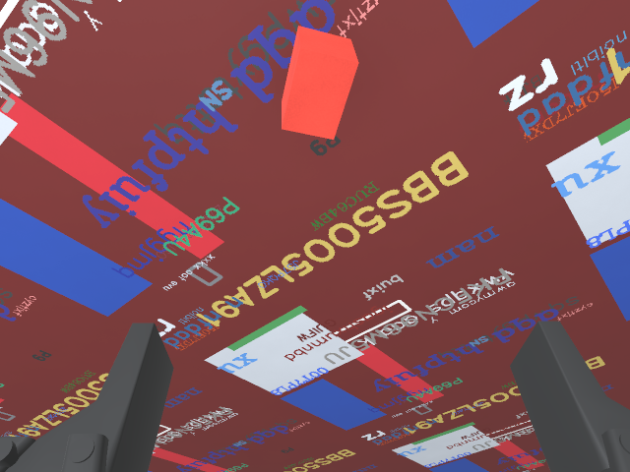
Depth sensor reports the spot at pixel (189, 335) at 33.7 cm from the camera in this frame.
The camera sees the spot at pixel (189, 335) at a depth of 33.7 cm.
